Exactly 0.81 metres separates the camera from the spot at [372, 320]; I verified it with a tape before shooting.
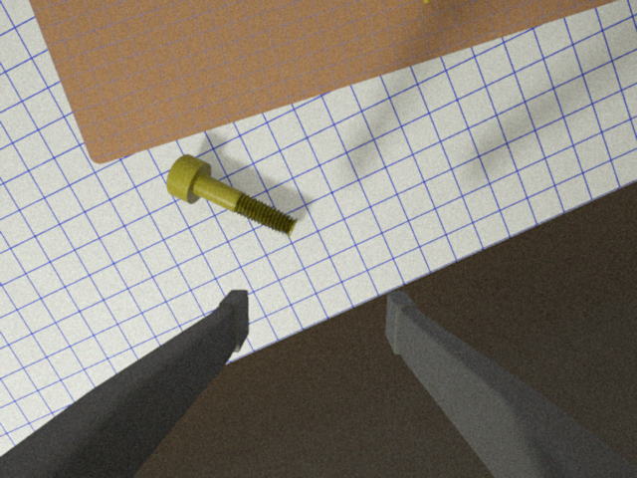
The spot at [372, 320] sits 0.81 metres from the camera.
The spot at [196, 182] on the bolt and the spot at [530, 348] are 0.54 metres apart.
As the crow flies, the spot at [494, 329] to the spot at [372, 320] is 0.32 metres.
